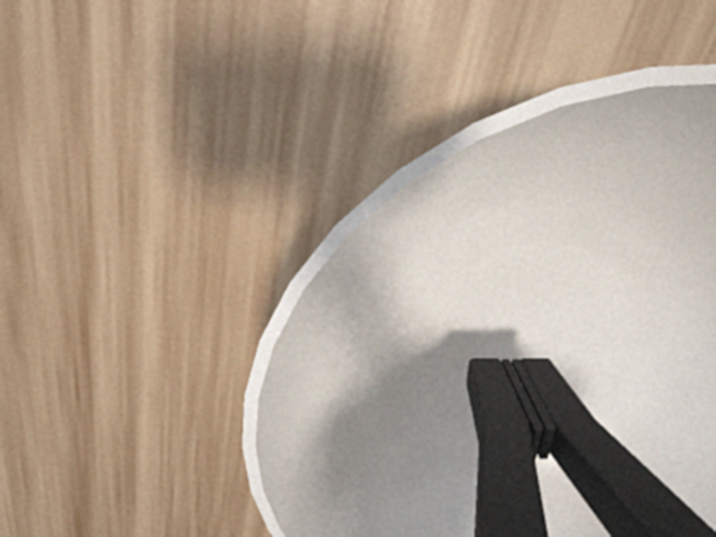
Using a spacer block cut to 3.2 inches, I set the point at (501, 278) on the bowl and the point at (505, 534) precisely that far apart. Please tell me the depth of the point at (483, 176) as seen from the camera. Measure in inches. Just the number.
4.5
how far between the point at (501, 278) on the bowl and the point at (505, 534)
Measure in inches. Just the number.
3.2
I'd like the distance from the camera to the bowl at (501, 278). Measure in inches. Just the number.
5.8
